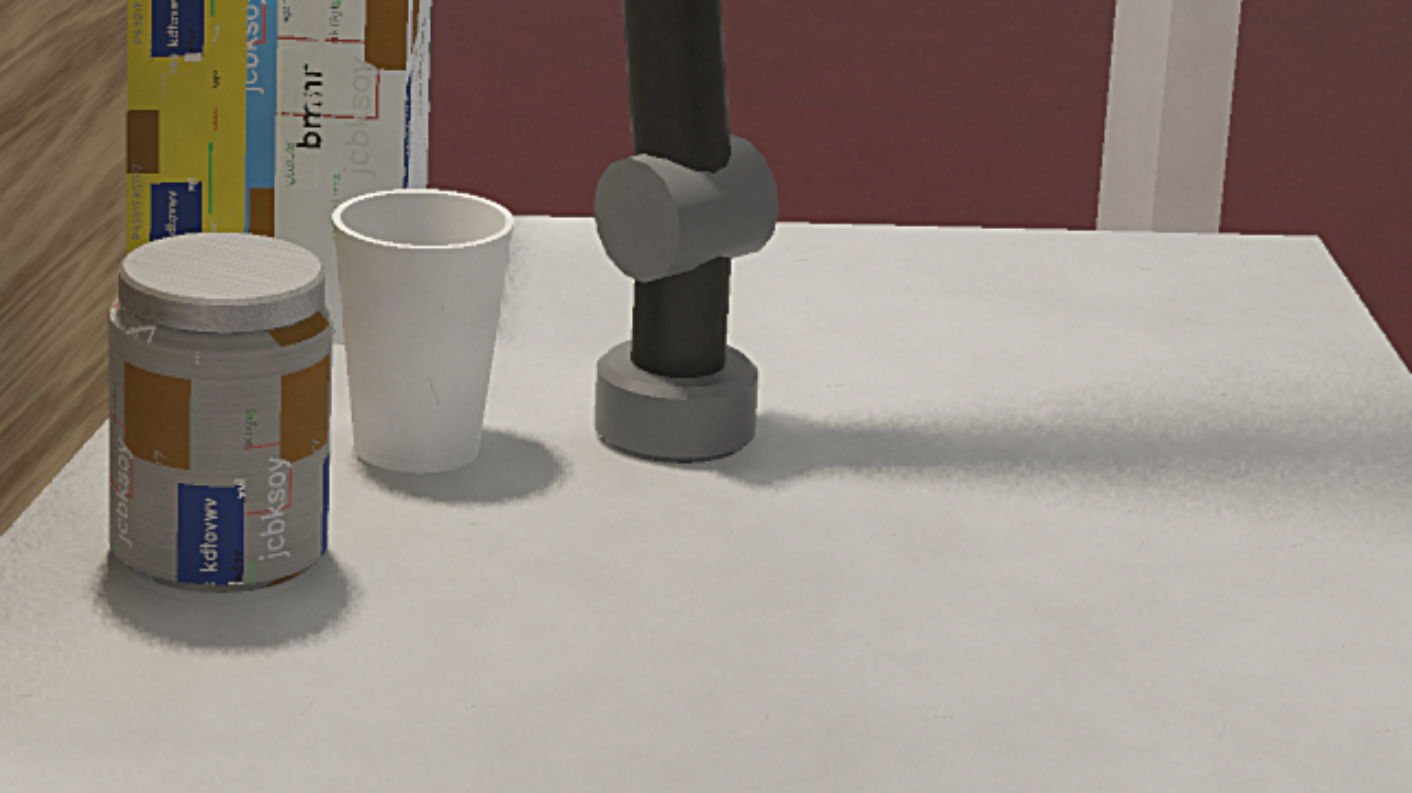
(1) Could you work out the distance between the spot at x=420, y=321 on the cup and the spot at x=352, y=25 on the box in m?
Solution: The segment joining the spot at x=420, y=321 on the cup and the spot at x=352, y=25 on the box has a length of 0.18 m.
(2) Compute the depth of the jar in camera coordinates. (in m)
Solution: The jar is at a depth of 1.52 m.
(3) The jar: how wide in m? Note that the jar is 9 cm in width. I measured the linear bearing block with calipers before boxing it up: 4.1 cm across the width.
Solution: Edge to edge, the jar spans 0.09 m.
